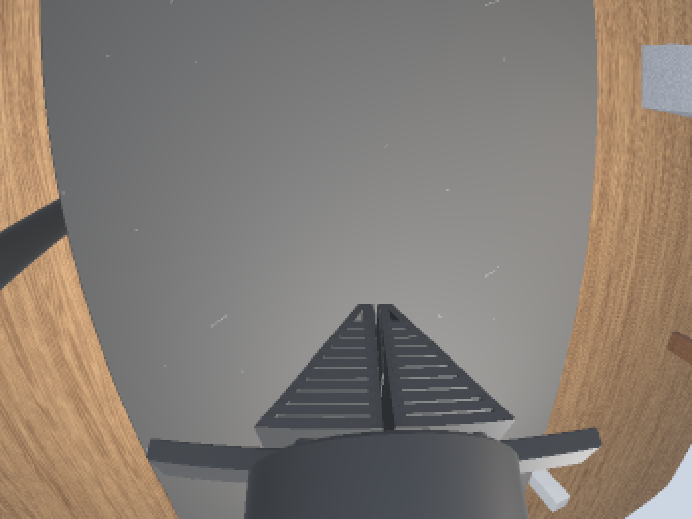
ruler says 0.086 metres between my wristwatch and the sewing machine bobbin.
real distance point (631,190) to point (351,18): 1.987 metres
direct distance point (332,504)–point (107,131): 0.387 metres
